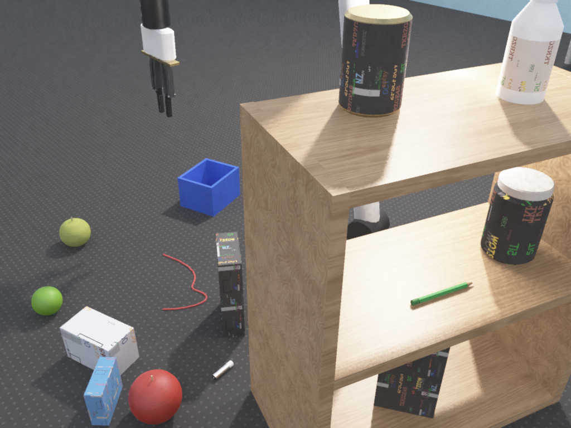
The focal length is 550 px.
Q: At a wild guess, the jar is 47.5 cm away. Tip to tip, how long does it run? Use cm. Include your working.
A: Depth: about 79.3 cm
Edge pixels: (506, 263), (529, 169)
Apparent size = sqrt((529 - 506)^2 + (263 - 169)^2) = 97 px
Physical size = depth * apparent size / focal length = 79.3 * 97 / 550 = 14.0 cm
